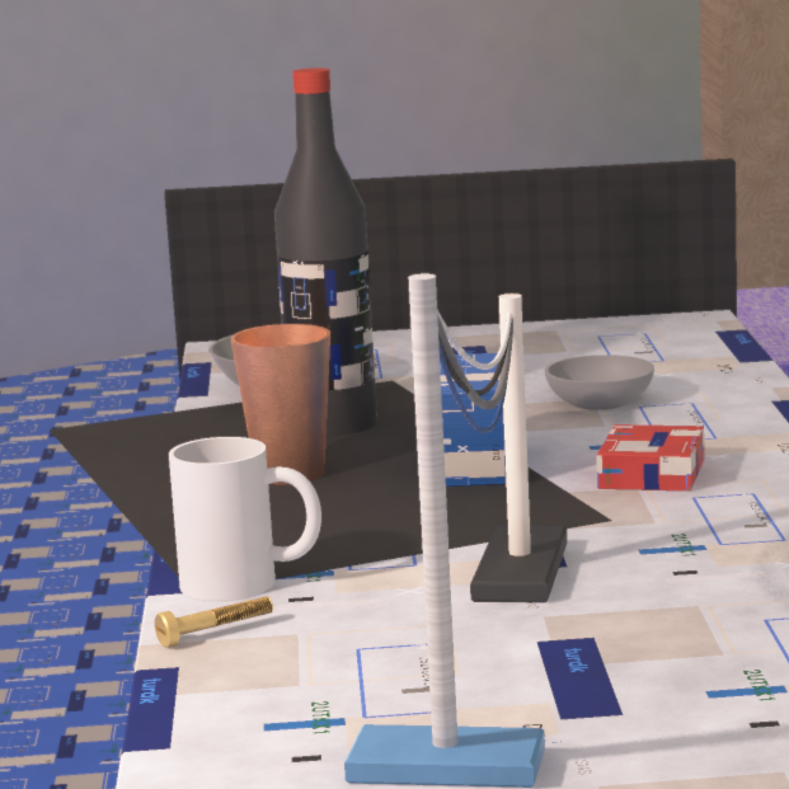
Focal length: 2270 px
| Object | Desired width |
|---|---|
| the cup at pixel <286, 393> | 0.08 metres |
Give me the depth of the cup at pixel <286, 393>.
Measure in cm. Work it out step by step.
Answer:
Actual size ~ 6.5 cm
Edges: (243, 402), (327, 402)
Size in pixels = 327 - 243 = 84 px
Depth = focal length * actual size / size in pixels = 2270 * 6.5 / 84 = 175.7 cm
